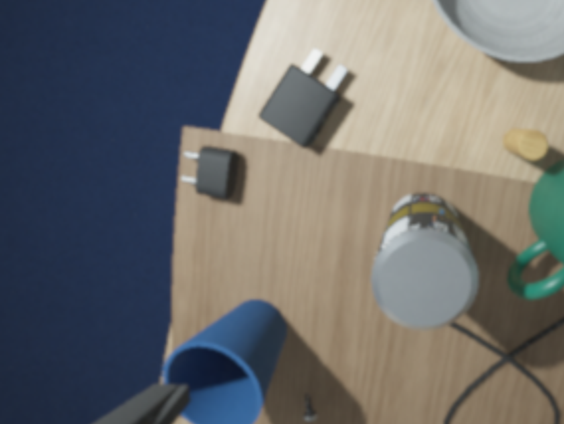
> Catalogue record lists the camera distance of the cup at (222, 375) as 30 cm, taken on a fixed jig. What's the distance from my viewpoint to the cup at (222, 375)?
30 cm.
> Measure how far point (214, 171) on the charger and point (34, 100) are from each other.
117.1 cm.
